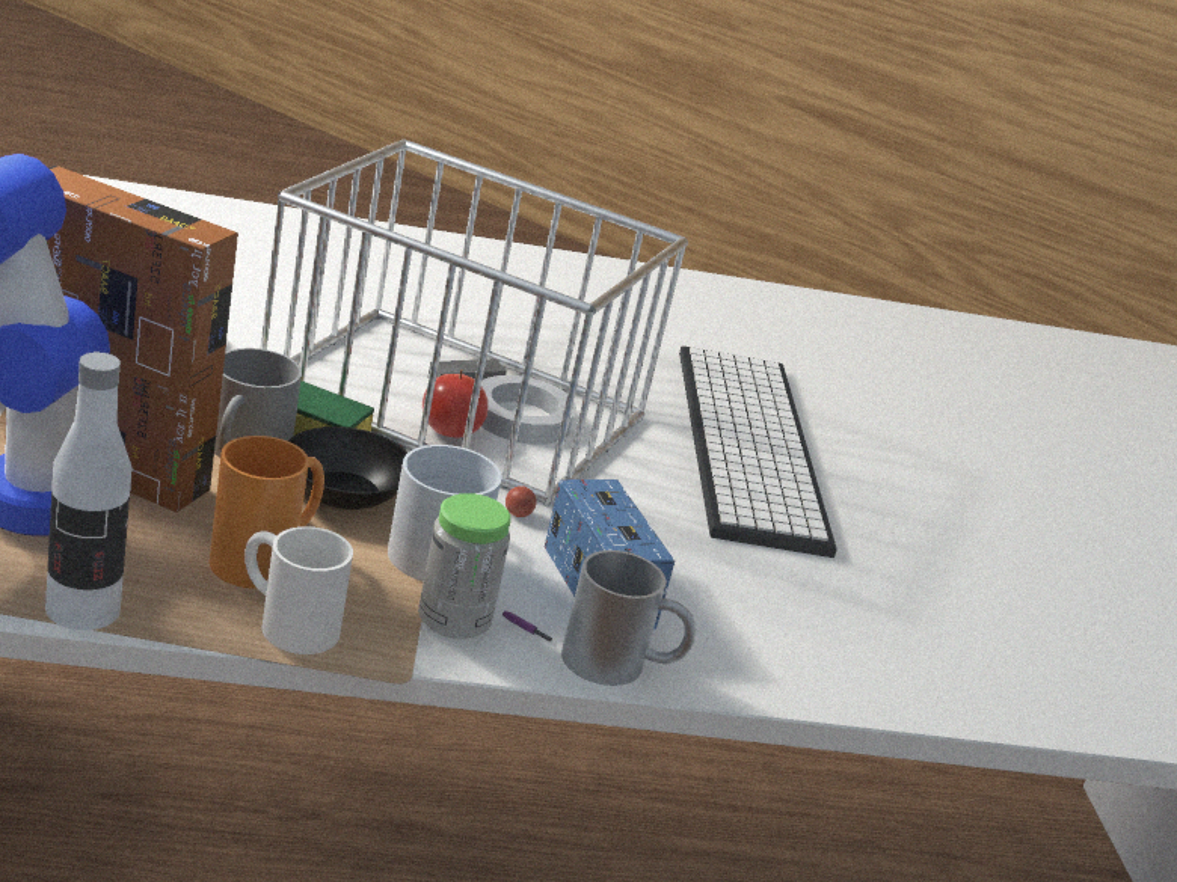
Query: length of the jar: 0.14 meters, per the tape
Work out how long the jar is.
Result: 0.14 meters.
